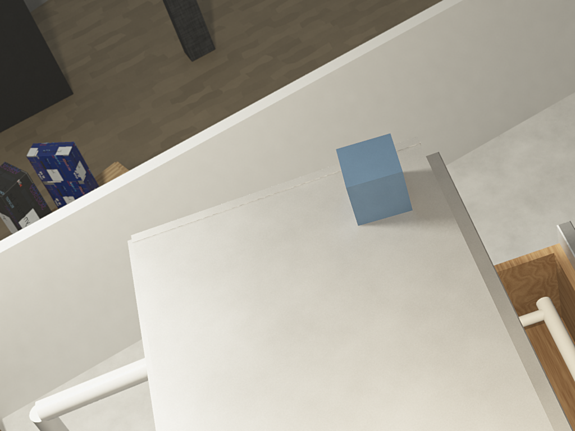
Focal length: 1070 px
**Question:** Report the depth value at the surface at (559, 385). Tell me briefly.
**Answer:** About 923 millimetres.

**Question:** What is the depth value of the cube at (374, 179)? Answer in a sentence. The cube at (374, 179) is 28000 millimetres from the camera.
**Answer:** About 733 millimetres, going by the photo. Is 28000 millimetres a typo?

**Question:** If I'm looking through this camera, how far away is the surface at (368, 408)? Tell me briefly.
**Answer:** It's roughly 661 millimetres from the lens.

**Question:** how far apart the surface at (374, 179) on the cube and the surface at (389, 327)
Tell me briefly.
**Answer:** Estimated: 104 millimetres.

